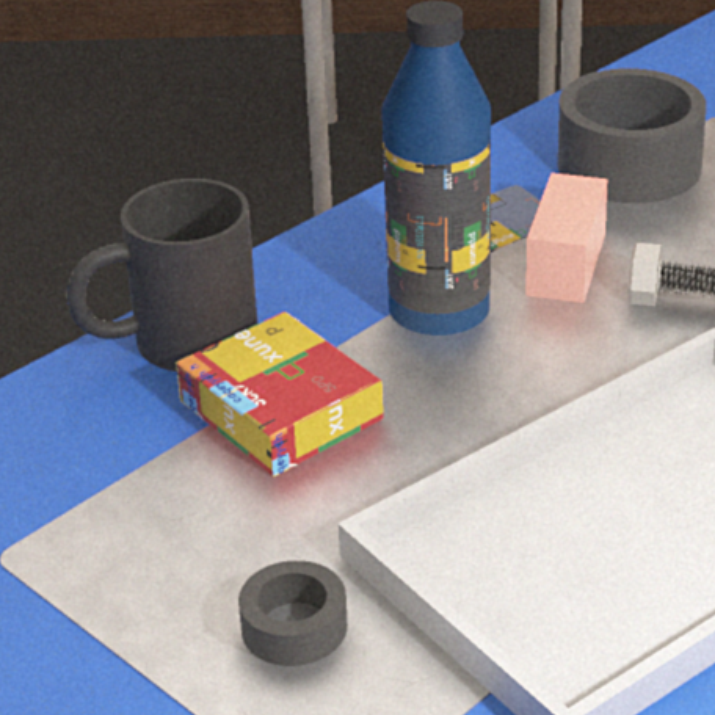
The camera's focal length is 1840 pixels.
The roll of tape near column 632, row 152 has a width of 9.1 cm.
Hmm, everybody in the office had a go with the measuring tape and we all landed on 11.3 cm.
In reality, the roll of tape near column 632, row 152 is 11.3 cm wide.
